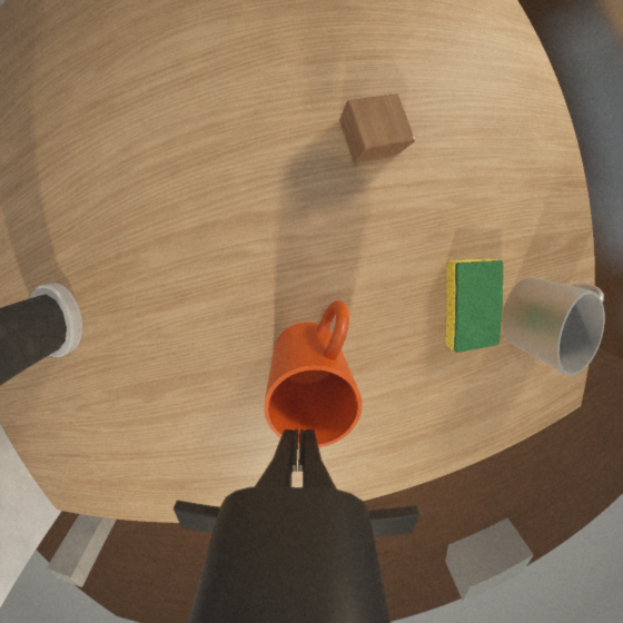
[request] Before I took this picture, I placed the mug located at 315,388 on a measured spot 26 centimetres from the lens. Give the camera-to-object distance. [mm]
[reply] 260 millimetres
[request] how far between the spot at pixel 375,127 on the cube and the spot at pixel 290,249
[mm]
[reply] ~121 millimetres
